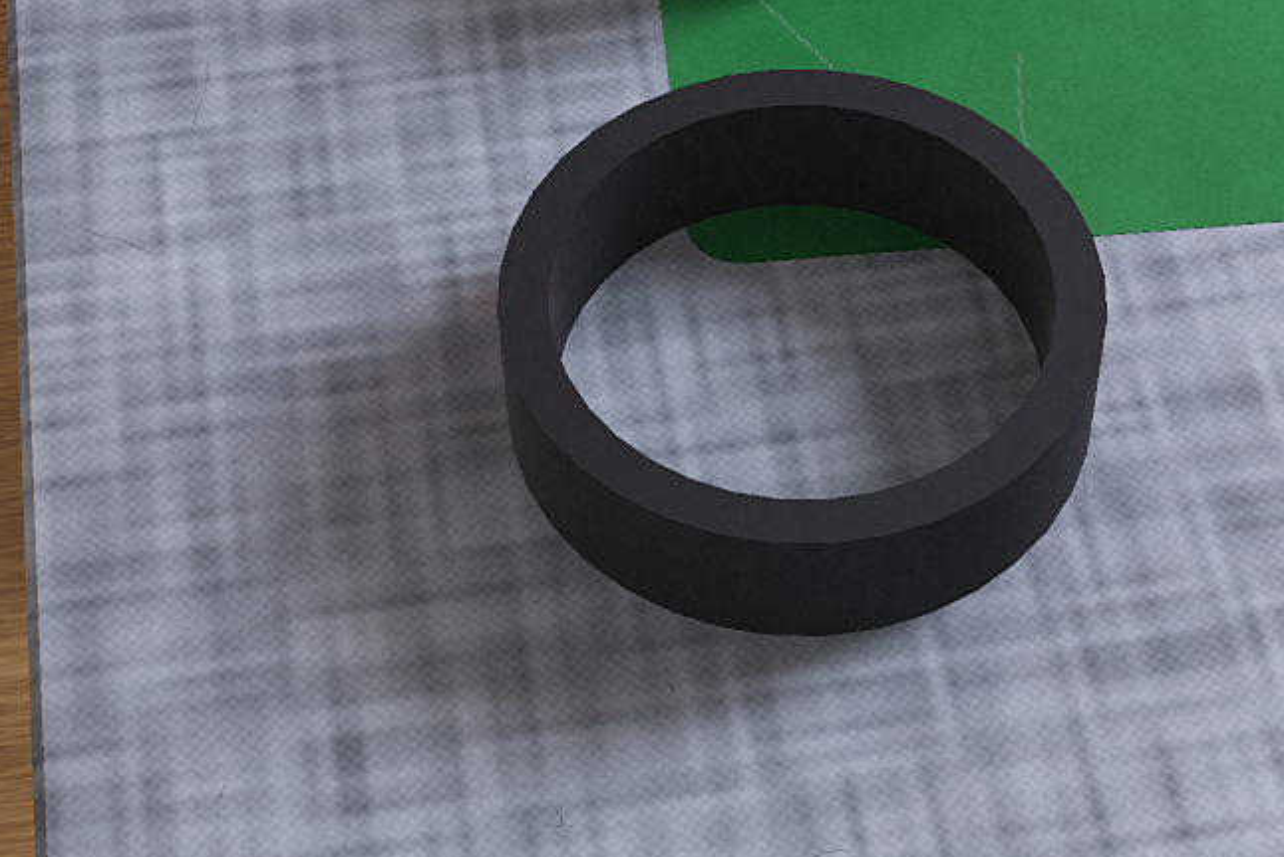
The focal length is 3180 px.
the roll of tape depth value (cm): 51
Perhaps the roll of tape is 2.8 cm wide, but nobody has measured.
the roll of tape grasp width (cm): 8.9
